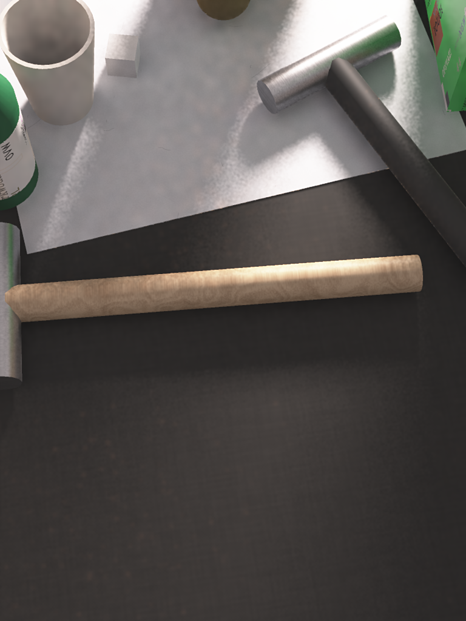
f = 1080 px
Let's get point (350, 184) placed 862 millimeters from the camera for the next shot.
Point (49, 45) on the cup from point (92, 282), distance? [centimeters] 18.5 cm
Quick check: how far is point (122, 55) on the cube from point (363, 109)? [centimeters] 17.9 cm
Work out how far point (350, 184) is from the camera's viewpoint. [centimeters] 77.4 cm
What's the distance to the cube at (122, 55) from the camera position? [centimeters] 78.7 cm
